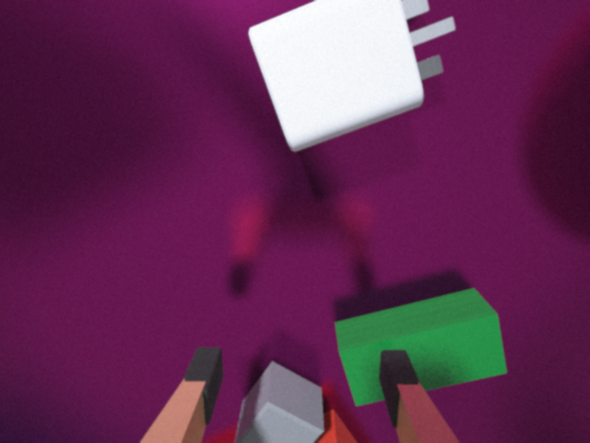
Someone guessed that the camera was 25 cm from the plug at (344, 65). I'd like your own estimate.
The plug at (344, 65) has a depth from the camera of 11.9 cm.
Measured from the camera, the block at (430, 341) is 16.6 cm away.
